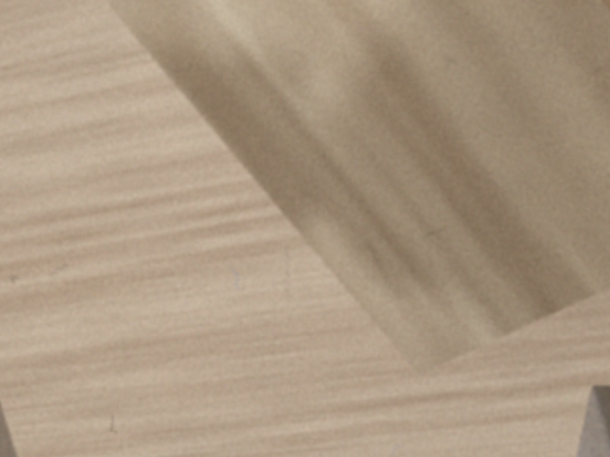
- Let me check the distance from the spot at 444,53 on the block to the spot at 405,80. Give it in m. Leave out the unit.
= 0.005
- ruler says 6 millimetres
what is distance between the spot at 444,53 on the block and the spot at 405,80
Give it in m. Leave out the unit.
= 0.006
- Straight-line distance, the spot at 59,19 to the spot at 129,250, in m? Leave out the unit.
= 0.055
